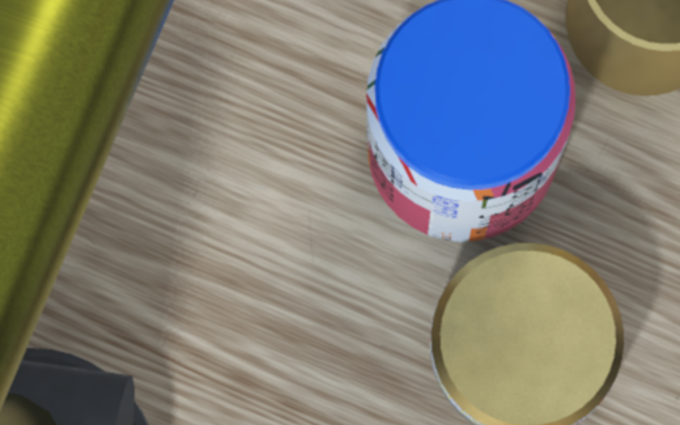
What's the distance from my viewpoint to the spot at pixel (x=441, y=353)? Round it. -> around 123 cm
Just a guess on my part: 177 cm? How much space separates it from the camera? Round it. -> around 123 cm
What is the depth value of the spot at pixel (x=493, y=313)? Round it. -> around 124 cm
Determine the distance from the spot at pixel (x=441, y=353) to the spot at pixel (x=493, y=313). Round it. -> around 3 cm
